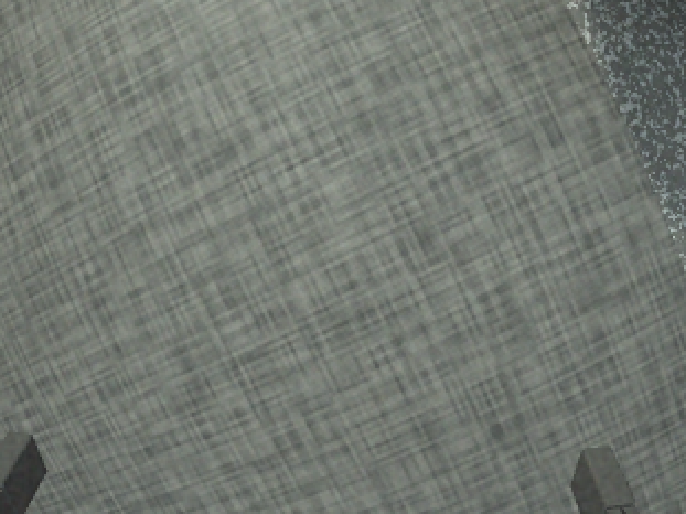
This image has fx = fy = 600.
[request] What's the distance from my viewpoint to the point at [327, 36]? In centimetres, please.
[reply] About 17.2cm.
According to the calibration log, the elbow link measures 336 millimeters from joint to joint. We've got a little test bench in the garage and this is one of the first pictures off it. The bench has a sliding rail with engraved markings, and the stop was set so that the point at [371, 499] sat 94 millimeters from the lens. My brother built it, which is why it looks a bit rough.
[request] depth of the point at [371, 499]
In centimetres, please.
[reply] 9.4cm.
